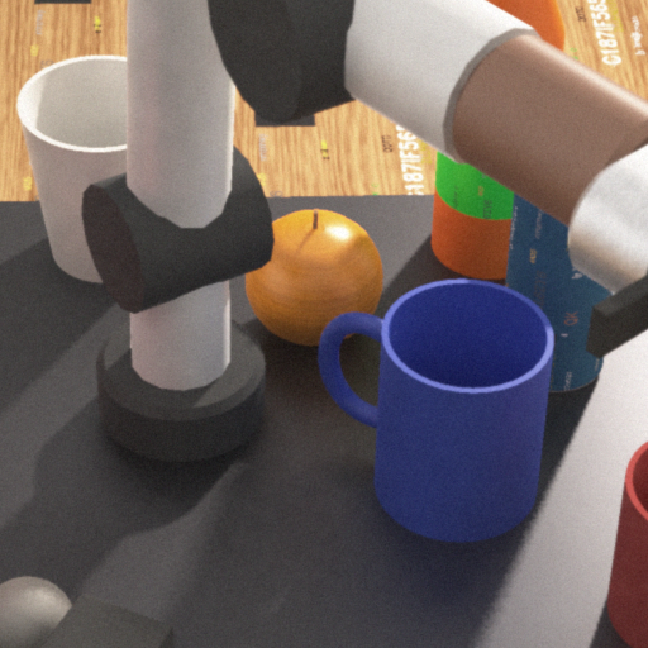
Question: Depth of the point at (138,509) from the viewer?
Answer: 1.138m

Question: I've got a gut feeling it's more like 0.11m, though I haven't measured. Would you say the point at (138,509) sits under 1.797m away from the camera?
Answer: yes

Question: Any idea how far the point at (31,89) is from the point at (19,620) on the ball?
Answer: 0.319m

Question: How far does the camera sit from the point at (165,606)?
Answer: 1.092m

